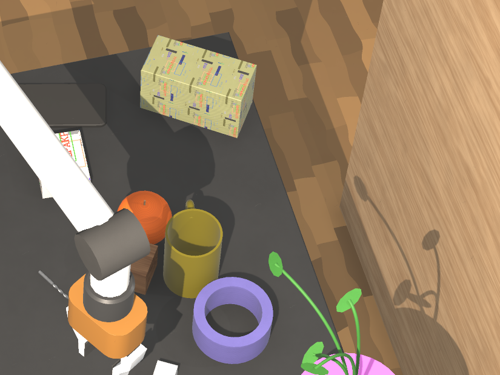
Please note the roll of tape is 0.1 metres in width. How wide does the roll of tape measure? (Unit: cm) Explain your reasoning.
Physical size = 10.0 cm (as stated)
There's nothing to calculate: the width is 10.0 cm.
